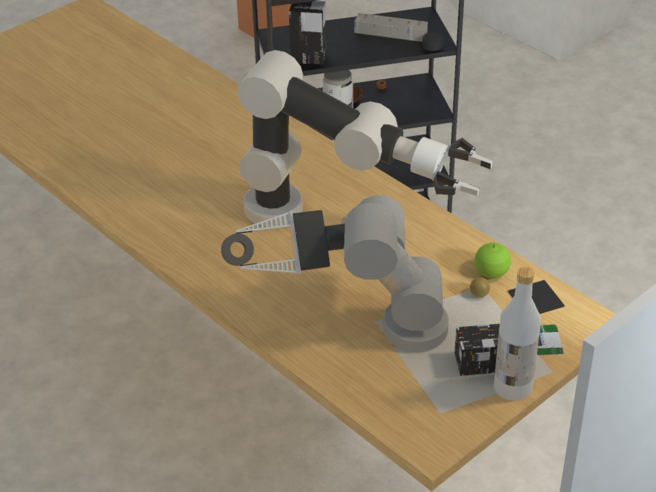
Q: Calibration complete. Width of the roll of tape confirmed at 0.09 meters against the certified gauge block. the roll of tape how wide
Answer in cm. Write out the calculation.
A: True span = 9.0 cm (given)
So the width is 9.0 cm.
